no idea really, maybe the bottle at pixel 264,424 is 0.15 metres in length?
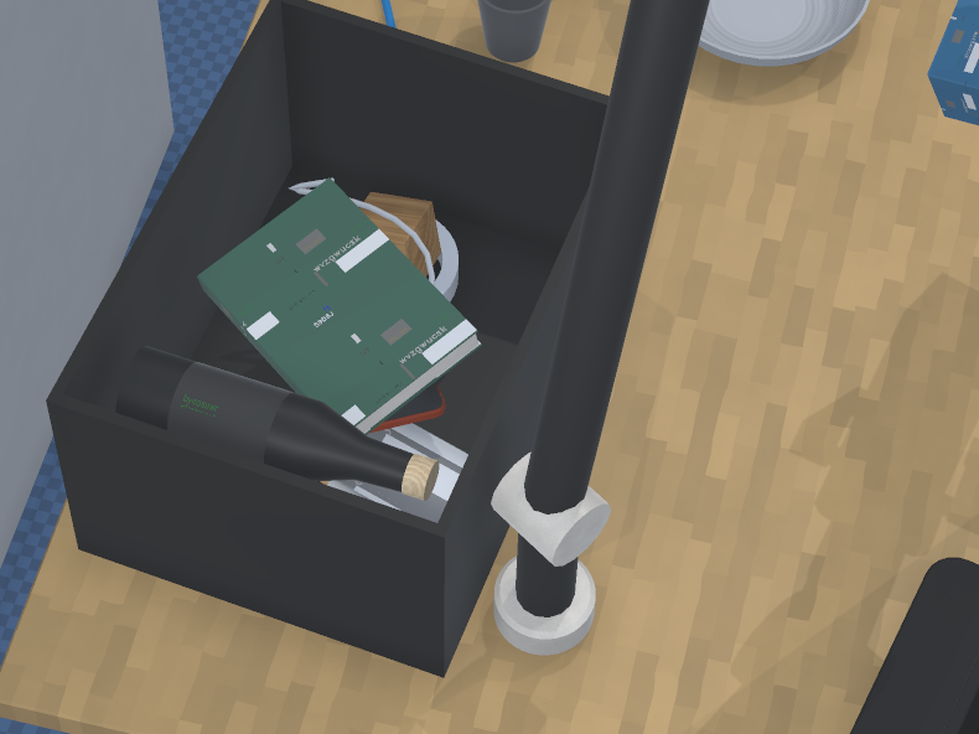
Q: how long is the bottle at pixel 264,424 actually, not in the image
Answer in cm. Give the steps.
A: Depth ~ 201.1 cm
Edges: (124, 376), (435, 480)
Size in pixels = sqrt((435 - 124)**2 + (480 - 376)**2) = 328 px
Focal length ~ 2840 px
Actual size = depth * size in pixels / focal length = 201.1 * 328 / 2840 = 23.2 cm
